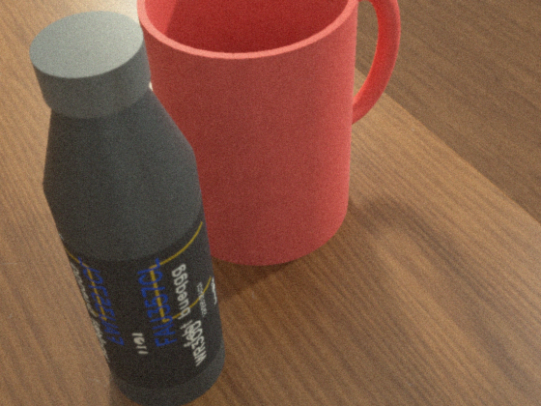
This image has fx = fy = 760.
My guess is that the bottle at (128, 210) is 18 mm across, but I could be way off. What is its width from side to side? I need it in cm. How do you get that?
Distance ≈ 23.3 cm
Endpoints: (58, 234), (199, 183)
Apparent span = √((199 - 58)² + (234 - 183)²) = 150 px
Real span = distance · apparent span / focal length = 23.3 · 150 / 760 = 4.6 cm
